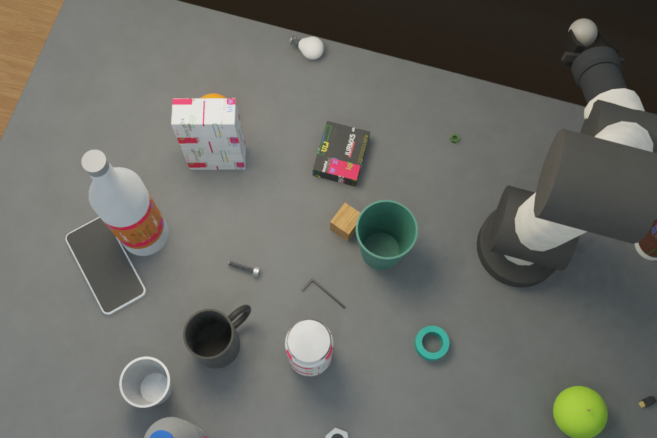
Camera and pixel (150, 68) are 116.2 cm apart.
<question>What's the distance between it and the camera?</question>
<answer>116.2 cm.</answer>
